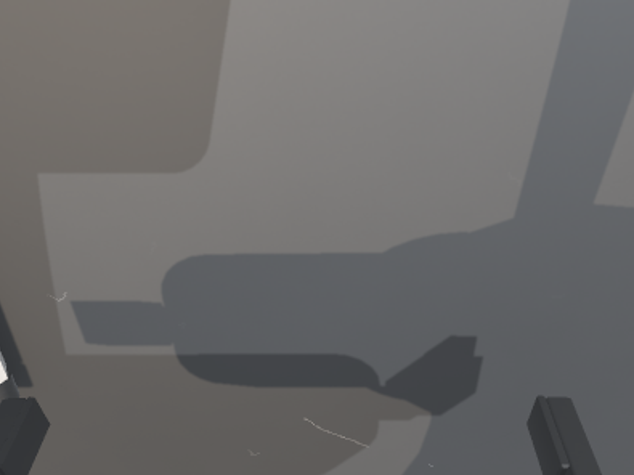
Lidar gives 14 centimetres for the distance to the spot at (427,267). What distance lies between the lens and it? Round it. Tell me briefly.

The depth of the spot at (427,267) is 14 centimetres.

